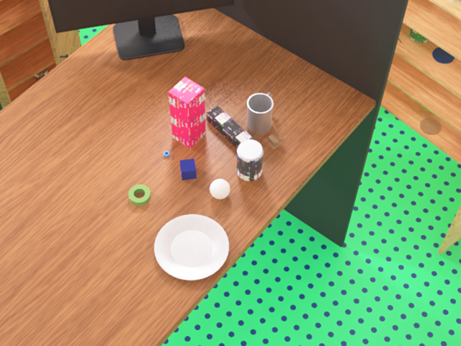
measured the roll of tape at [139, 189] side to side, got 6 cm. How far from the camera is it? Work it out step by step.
Real span ≈ 6.0 cm, as given
Opposite edges: (128, 195), (150, 195)
Span in the image = 150 - 128 = 22 px
Focal length ≈ 760 px
Distance from the camera = focal length * real span / span in the image = 760 * 6.0 / 22 = 207.3 cm
